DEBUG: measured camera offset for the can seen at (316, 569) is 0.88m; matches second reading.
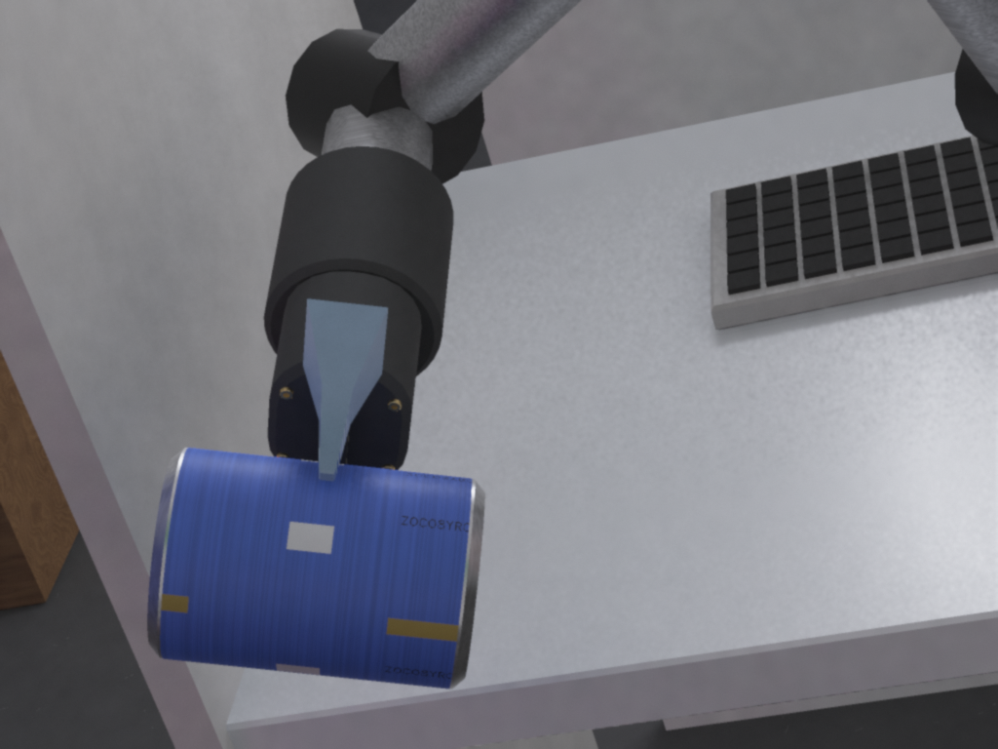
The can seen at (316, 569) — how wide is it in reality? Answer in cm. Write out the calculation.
Depth ≈ 88.0 cm (your figure)
Edges: (303, 673), (324, 481)
Size in the image = sqrt((324 - 303)^2 + (673 - 481)^2) = 193 px
Focal length ≈ 2370 px
True size = depth * size in the image / focal length = 88.0 * 193 / 2370 = 7.2 cm
